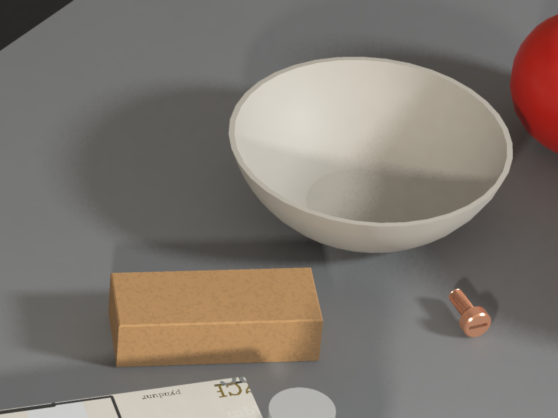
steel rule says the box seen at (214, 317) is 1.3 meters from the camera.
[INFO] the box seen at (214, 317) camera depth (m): 1.3
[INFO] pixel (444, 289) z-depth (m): 1.4
